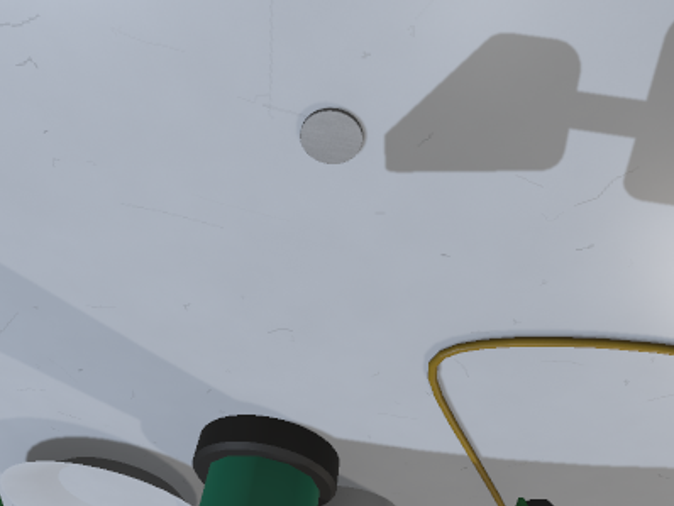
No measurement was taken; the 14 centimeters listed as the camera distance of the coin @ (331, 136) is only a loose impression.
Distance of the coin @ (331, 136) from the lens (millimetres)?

193 mm

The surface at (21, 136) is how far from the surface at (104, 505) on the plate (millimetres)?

361 mm

